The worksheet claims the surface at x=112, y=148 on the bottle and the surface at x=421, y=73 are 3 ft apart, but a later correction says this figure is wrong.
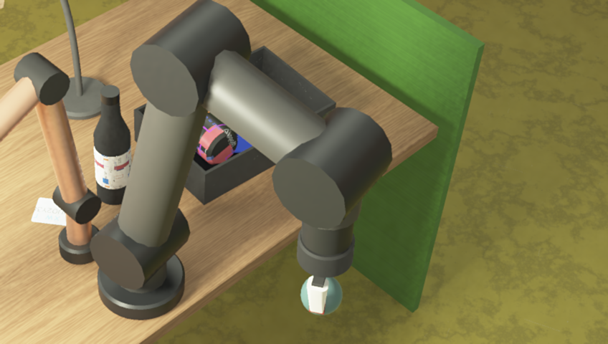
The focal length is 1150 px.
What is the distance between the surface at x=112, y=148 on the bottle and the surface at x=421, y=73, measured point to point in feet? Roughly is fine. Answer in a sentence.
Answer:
The 3D distance between the surface at x=112, y=148 on the bottle and the surface at x=421, y=73 comes to 2 ft.
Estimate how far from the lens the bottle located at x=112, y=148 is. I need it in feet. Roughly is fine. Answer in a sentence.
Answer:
The bottle located at x=112, y=148 has a depth from the camera of 6 ft.
